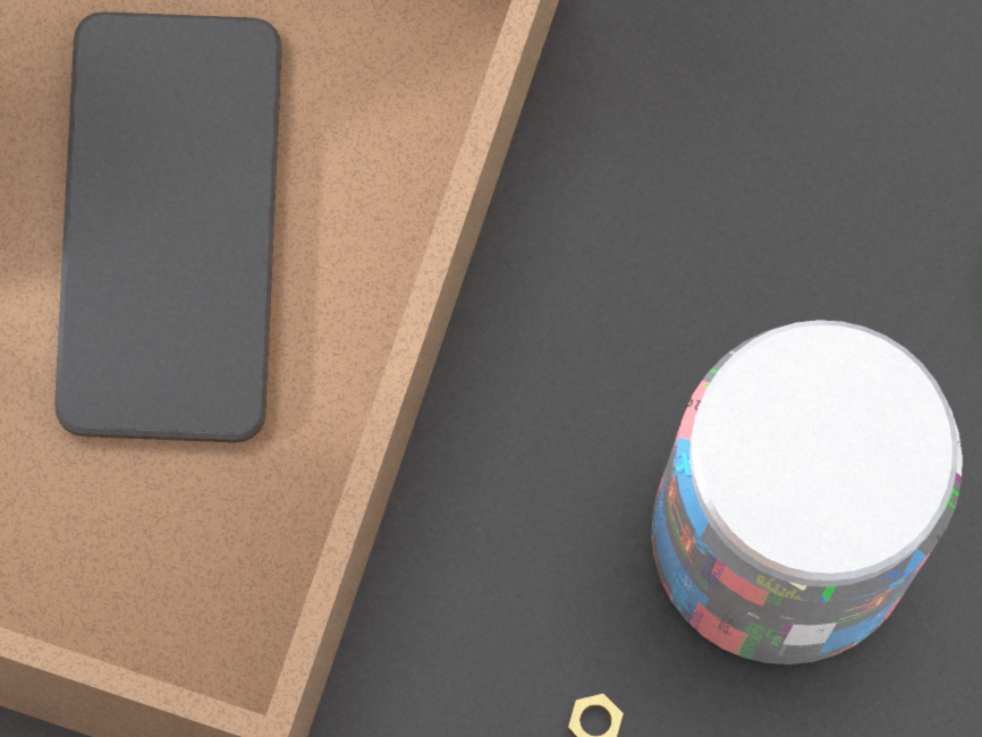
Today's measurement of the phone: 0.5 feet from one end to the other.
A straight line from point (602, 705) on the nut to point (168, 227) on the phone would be 0.7 feet long.
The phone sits 6 feet from the camera.
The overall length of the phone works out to 0.5 feet.
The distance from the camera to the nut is 5.9 feet.
